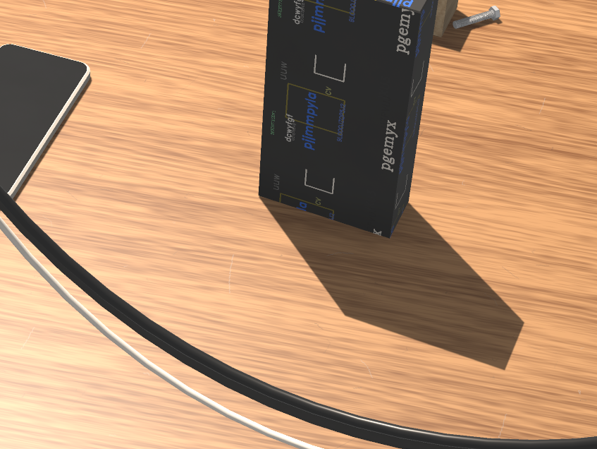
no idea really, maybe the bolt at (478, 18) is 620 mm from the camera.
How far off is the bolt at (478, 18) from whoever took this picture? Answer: About 1225 mm from the camera.
